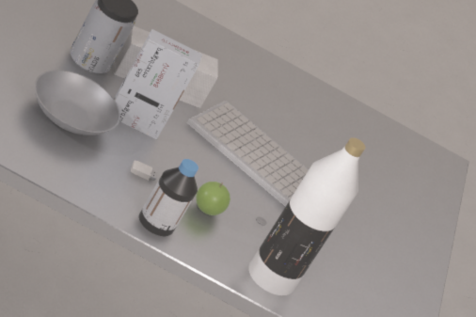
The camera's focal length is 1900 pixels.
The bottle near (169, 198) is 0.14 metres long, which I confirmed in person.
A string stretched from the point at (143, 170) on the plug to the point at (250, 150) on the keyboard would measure 0.27 metres.
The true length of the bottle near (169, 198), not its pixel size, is 0.14 metres.
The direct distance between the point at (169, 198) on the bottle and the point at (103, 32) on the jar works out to 0.41 metres.
